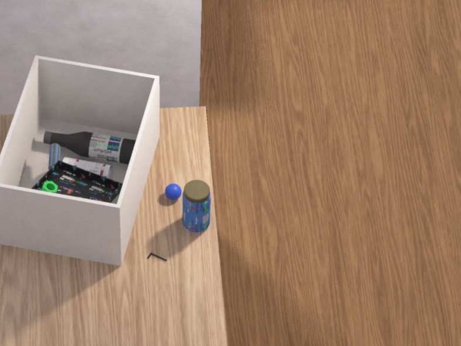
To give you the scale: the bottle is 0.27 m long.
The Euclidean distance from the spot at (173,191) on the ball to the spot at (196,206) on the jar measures 0.16 m.
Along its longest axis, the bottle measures 0.27 m.
